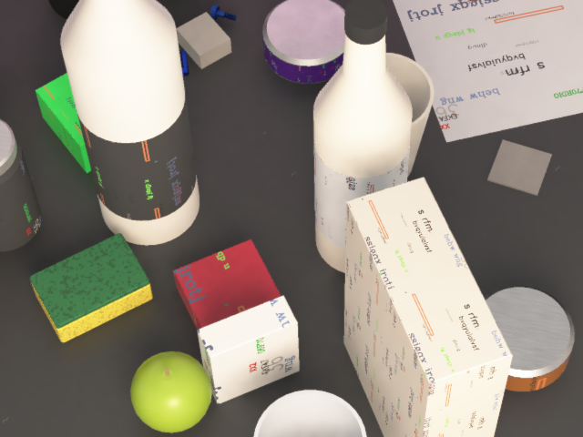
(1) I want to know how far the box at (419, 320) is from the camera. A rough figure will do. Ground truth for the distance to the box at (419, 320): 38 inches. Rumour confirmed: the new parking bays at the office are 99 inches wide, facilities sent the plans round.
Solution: 38 inches
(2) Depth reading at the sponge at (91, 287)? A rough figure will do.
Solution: 47 inches
